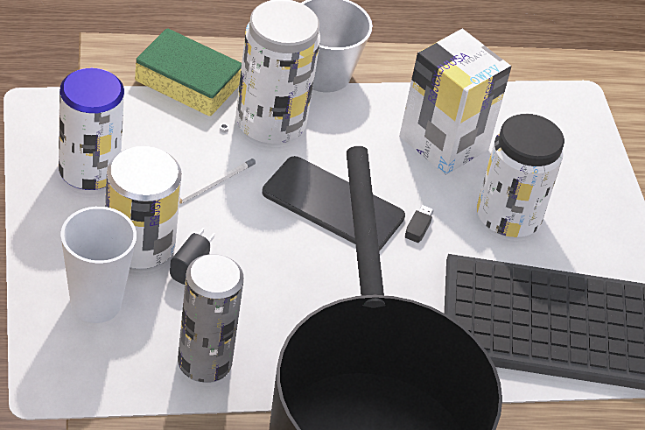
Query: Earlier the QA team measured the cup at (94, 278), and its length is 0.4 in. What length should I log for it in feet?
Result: 0.4 in can't be right. It looks like about 0.4 feet.
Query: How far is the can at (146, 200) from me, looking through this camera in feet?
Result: 5.3 feet
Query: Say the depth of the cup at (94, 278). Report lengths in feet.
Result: 5.2 feet
